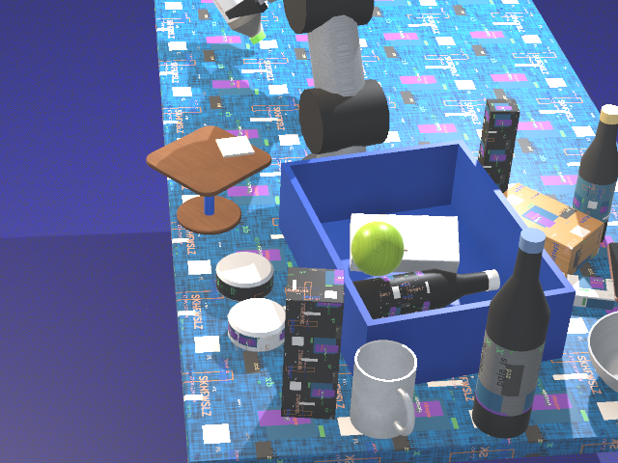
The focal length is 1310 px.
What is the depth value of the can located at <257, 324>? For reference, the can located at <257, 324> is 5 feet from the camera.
5 feet.
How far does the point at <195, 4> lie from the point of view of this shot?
7 feet.
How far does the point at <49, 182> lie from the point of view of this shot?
9 feet.
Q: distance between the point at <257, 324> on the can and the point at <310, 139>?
1 foot.
